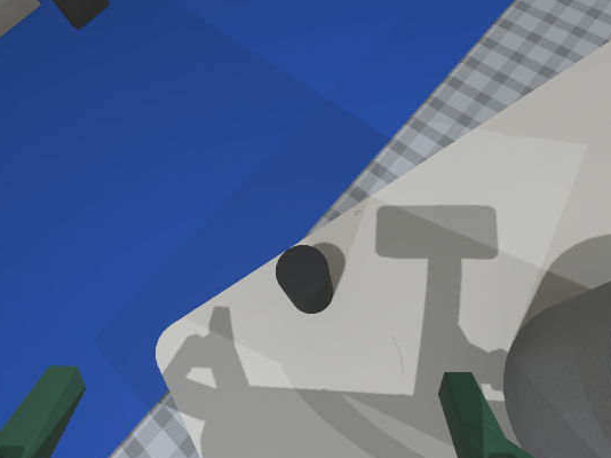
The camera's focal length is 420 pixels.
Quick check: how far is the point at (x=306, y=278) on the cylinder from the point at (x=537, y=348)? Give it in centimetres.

About 9.4 cm, straight-line.

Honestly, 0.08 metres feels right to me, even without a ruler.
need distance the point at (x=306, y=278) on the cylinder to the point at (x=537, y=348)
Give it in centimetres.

9.4 cm or so.

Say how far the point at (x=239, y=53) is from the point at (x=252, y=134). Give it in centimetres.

Roughly 30.7 cm.

